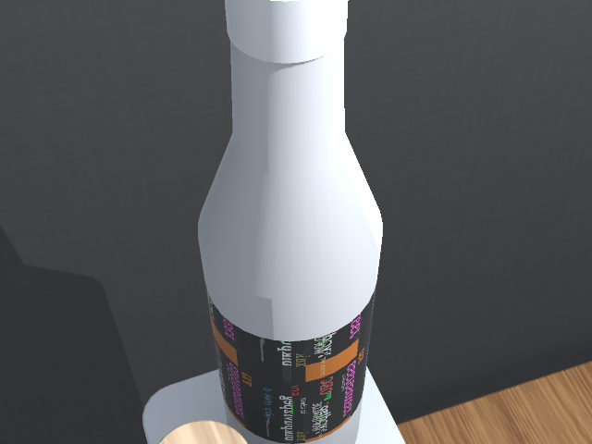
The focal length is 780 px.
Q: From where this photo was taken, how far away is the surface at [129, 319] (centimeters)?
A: roughly 42.2 centimeters
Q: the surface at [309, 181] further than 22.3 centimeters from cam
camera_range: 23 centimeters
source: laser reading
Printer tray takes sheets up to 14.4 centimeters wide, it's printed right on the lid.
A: yep
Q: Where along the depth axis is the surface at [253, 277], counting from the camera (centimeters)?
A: roughly 24.8 centimeters
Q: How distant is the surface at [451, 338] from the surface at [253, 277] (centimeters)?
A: roughly 39 centimeters
